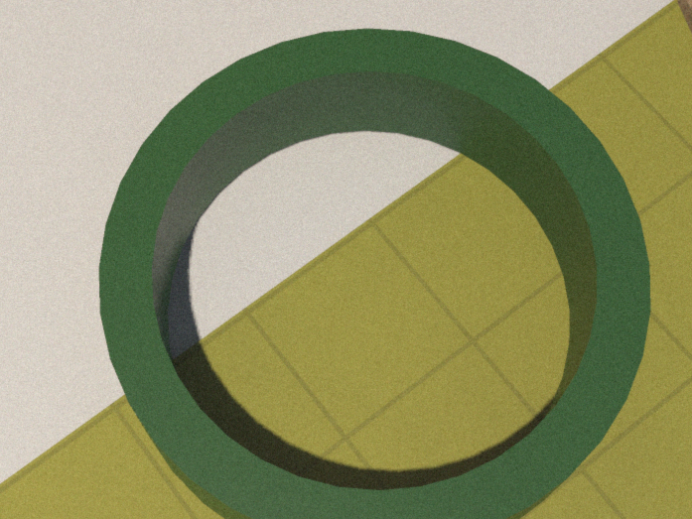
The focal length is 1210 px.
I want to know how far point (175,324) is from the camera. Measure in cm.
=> 22.9
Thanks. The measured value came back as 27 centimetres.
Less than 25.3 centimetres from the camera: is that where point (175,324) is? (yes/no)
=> No
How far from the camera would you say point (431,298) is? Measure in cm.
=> 27.2
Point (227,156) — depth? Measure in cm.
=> 26.8
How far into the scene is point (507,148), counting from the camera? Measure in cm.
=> 26.8
